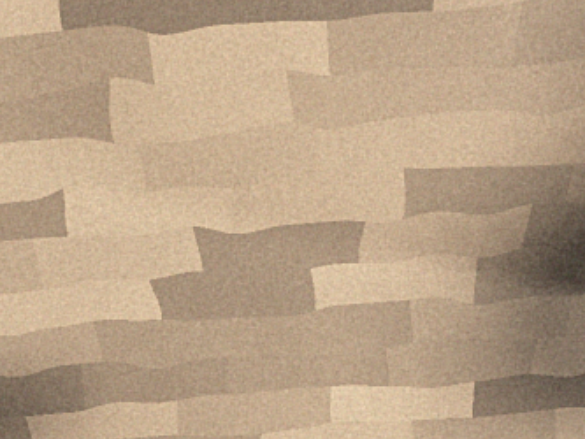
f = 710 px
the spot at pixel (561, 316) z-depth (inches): 6.7
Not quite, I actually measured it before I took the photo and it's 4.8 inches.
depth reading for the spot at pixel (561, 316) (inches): 4.8
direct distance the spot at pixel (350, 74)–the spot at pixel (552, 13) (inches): 1.2
